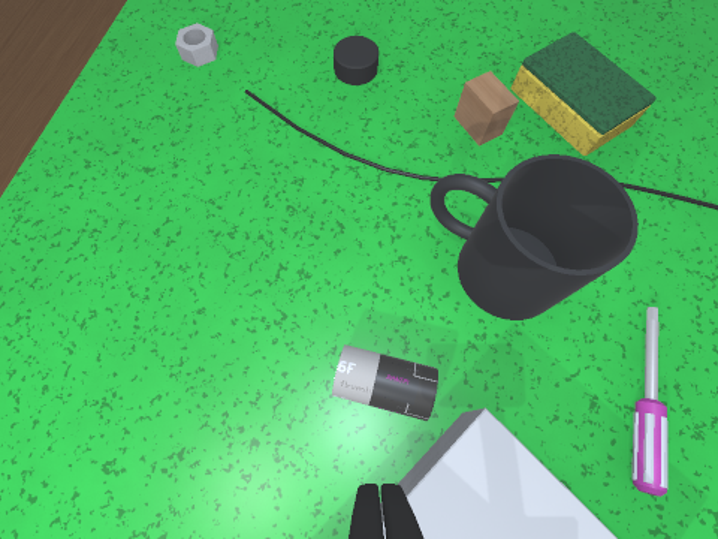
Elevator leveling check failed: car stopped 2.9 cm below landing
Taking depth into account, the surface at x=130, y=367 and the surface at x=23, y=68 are 161.6 cm apart.
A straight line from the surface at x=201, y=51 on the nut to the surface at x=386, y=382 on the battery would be 33.7 cm long.
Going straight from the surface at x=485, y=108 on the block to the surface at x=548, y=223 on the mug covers 10.3 cm.
